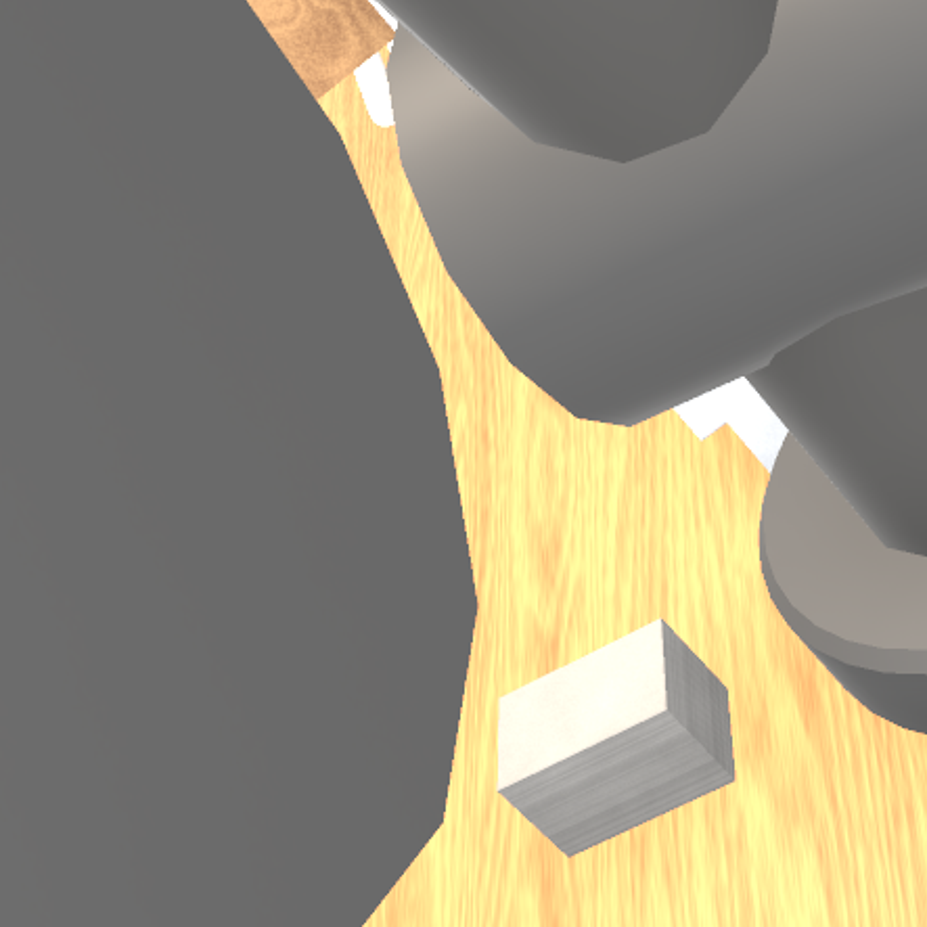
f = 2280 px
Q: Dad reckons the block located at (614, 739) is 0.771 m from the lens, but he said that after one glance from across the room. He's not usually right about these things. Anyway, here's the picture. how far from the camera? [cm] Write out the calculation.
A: True span ~ 4.5 cm
Edge pixels: (573, 661), (652, 818)
Apparent span = sqrt((652 - 573)**2 + (818 - 661)**2) = 176 px
Depth = focal length * true span / apparent span = 2280 * 4.5 / 176 = 58.3 cm
